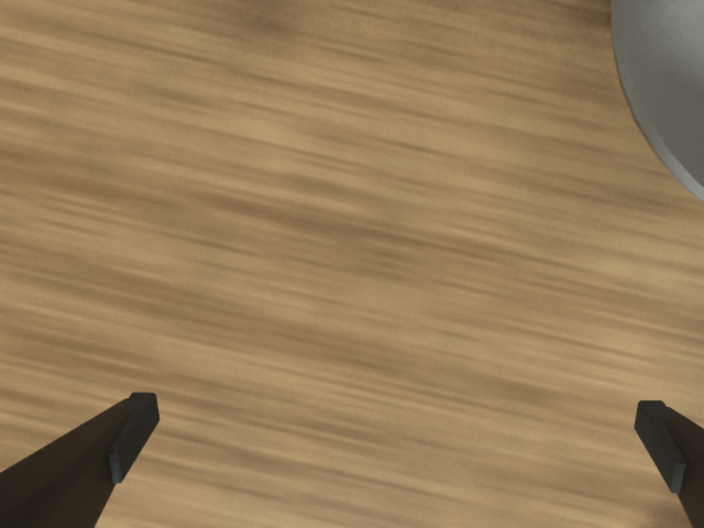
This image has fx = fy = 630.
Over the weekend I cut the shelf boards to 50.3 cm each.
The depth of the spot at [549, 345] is 21.4 cm.
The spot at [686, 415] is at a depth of 21.1 cm.
